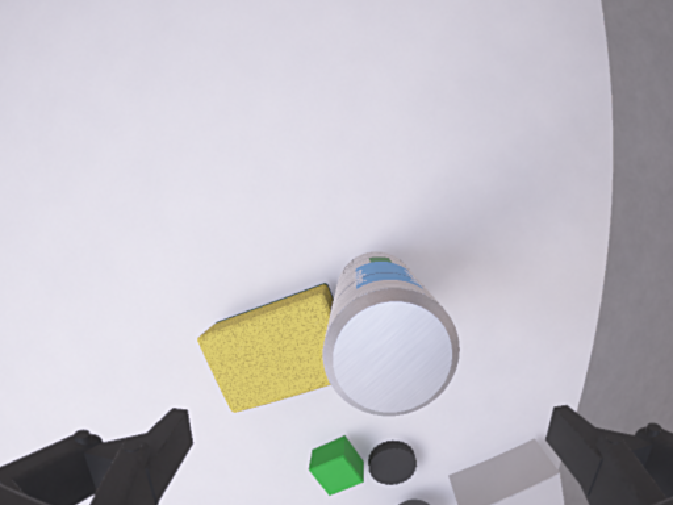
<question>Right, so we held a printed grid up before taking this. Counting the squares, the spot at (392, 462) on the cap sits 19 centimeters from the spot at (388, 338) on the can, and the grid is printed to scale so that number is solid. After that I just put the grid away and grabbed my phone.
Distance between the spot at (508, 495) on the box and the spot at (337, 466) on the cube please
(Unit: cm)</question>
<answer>about 12.9 centimeters</answer>
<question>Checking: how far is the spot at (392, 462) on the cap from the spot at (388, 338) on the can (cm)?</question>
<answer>19 centimeters</answer>
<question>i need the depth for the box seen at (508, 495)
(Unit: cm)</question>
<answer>about 23.7 centimeters</answer>
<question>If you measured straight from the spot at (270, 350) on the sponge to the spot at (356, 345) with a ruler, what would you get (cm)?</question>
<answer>about 11.5 centimeters</answer>
